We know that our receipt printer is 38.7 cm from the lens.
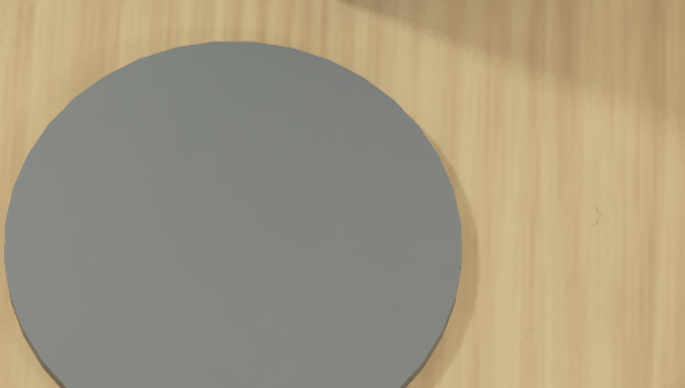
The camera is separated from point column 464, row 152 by 88.5 cm.
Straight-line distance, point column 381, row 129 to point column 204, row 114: 3.9 cm.
